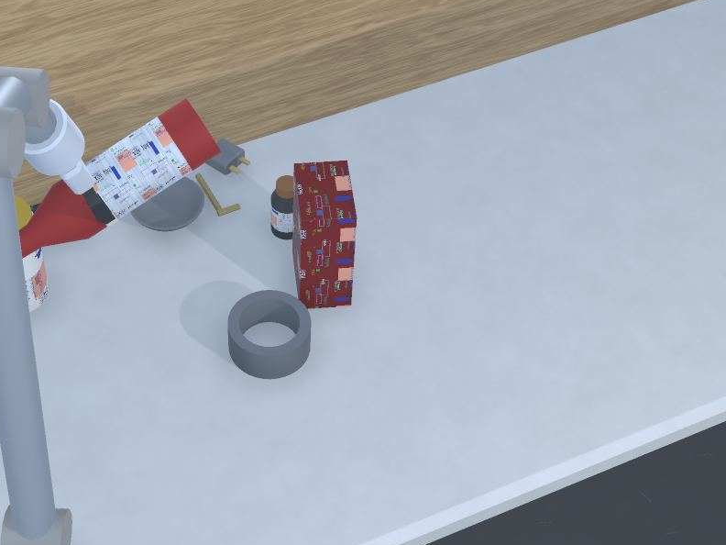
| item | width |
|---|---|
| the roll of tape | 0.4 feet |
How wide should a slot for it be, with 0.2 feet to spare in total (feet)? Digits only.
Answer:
0.6
